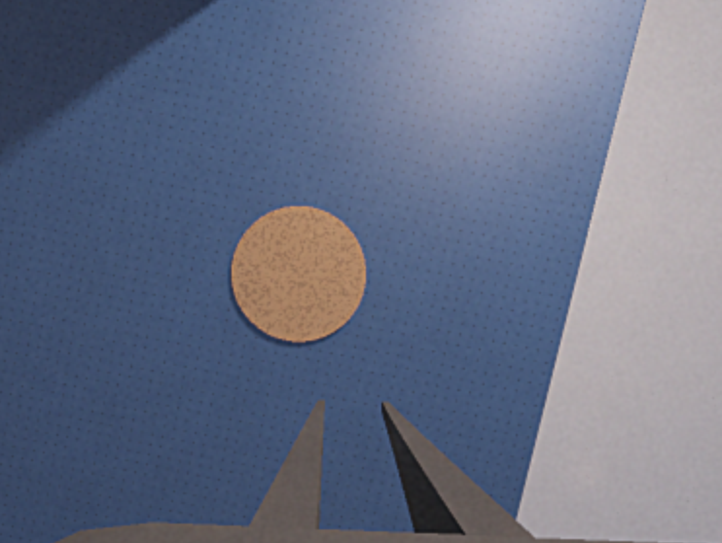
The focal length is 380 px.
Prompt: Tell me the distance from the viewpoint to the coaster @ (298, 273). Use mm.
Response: 284

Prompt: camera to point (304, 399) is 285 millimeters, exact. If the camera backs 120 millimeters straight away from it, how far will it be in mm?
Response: 405

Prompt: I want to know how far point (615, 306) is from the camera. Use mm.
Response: 981

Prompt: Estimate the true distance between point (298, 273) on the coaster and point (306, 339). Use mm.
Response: 50

